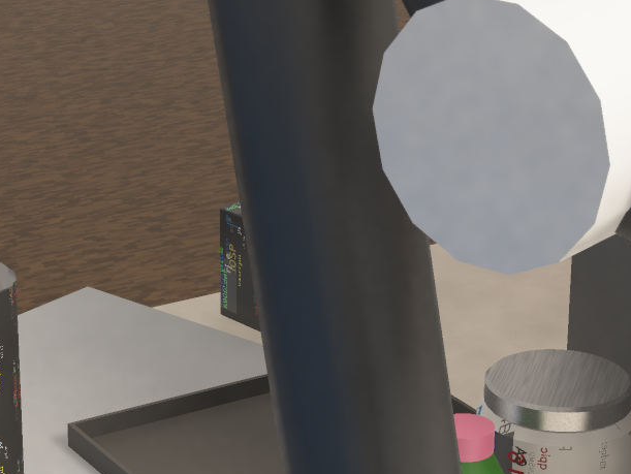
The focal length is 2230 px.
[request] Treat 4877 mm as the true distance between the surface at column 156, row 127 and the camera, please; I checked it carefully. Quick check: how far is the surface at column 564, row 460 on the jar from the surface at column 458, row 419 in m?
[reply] Straight line: 0.068 metres.
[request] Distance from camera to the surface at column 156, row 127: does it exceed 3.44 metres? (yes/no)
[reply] yes
